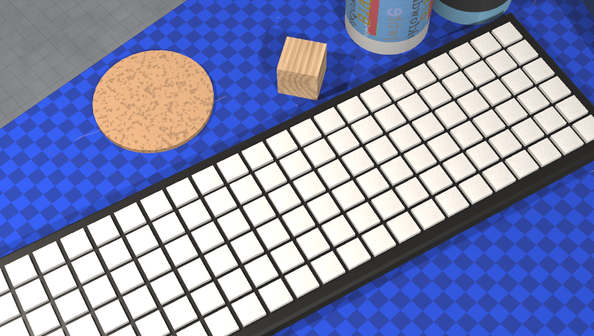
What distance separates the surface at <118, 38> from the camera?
About 1.52 meters.
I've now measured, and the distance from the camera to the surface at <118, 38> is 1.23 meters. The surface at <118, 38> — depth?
1.23 meters.
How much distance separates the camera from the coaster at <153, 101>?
About 0.52 meters.
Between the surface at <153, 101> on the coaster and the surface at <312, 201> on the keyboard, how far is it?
About 0.12 meters.
